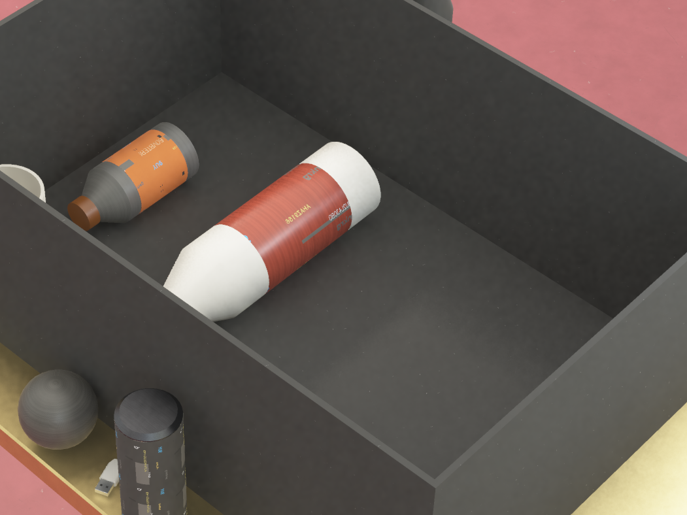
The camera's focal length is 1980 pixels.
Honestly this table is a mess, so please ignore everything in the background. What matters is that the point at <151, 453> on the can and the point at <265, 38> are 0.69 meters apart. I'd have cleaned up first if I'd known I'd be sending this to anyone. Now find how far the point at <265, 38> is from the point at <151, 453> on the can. 0.69 meters
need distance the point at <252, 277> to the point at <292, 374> ~0.12 meters
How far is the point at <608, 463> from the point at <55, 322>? ~0.6 meters
